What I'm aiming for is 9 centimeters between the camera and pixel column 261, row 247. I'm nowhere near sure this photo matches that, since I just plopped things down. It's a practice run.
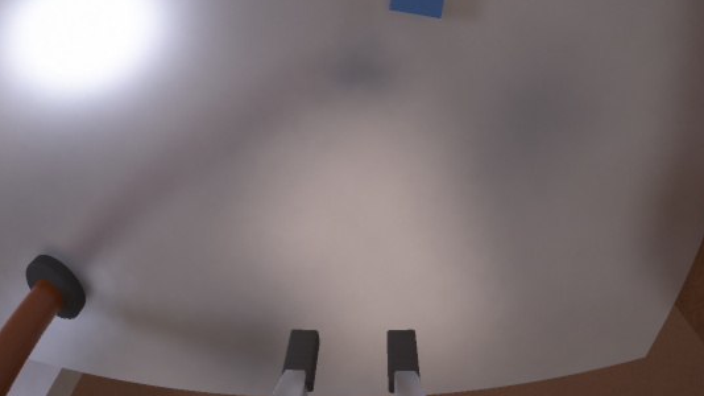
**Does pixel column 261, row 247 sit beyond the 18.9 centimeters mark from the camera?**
Yes

